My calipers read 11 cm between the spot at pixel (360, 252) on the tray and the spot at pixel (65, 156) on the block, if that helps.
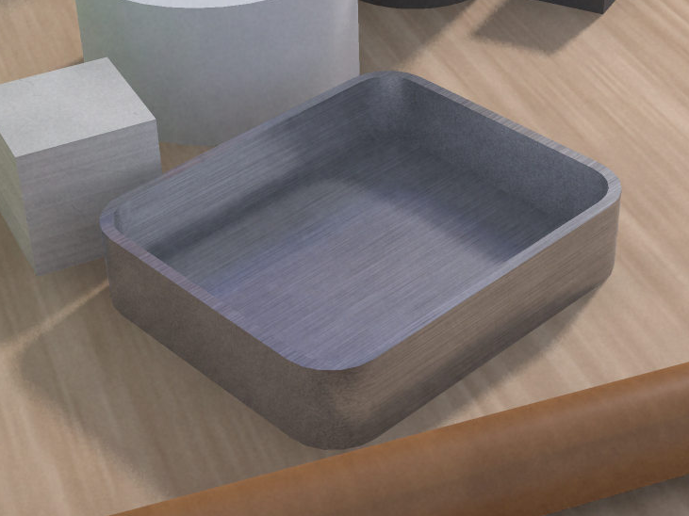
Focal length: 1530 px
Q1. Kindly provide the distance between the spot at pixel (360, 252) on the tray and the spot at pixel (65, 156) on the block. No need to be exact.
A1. According to the information above, 11 cm.

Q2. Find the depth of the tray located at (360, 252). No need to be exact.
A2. The depth is 55 cm.

